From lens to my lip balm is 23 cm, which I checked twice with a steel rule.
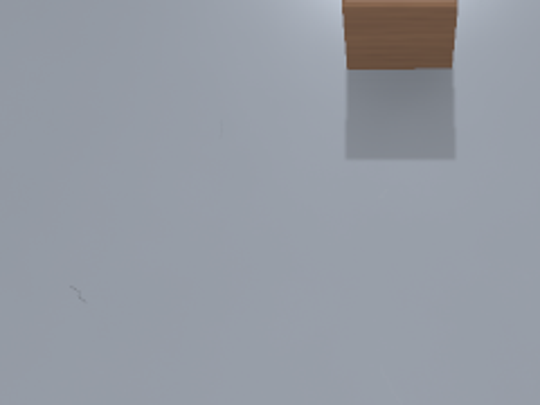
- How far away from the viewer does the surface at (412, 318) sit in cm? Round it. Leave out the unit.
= 25
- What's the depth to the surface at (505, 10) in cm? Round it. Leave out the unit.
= 29
